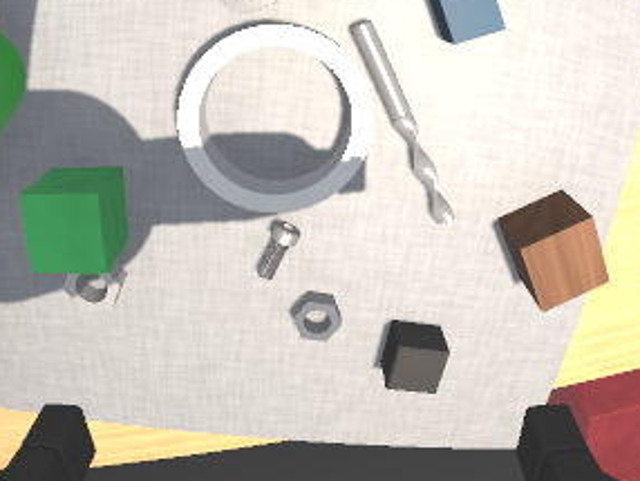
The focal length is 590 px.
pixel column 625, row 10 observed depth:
28 centimeters
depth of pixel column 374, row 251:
33.9 centimeters
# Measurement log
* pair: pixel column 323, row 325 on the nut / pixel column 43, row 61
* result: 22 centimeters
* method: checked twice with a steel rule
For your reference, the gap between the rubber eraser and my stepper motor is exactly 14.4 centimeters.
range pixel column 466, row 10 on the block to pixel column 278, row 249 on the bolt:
15.8 centimeters
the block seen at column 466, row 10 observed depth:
25.3 centimeters
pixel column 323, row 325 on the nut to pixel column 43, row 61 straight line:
22 centimeters
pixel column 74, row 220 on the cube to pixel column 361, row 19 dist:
17.2 centimeters
